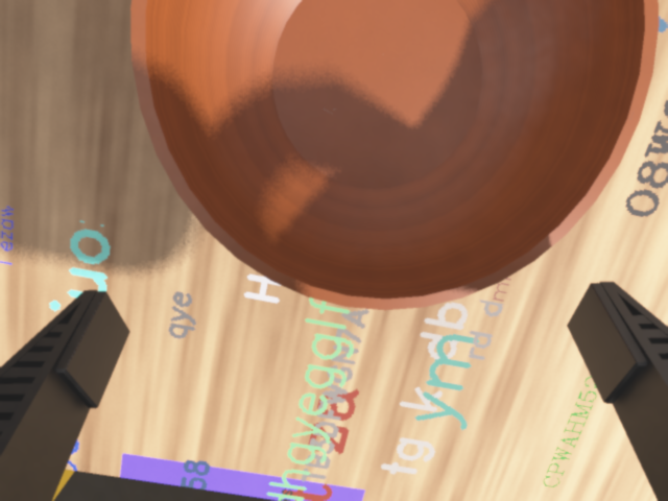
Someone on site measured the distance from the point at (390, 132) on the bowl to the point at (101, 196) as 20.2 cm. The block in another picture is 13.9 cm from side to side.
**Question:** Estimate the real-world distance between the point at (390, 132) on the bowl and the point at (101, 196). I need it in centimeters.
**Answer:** 20.2 cm

